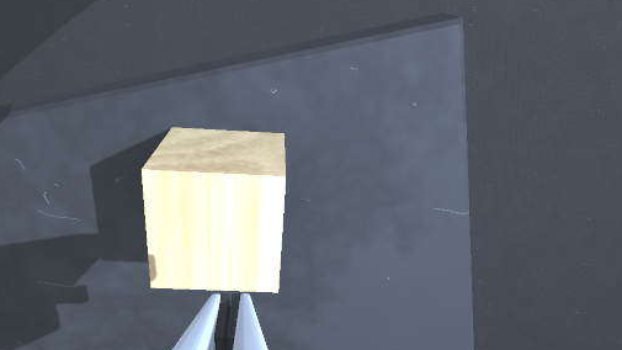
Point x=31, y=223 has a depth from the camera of 199 mm.
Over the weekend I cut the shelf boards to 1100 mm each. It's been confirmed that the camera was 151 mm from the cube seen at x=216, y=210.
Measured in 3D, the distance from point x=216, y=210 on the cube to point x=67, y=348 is 146 mm.
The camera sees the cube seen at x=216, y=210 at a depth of 151 mm.
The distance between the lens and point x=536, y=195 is 1300 mm.
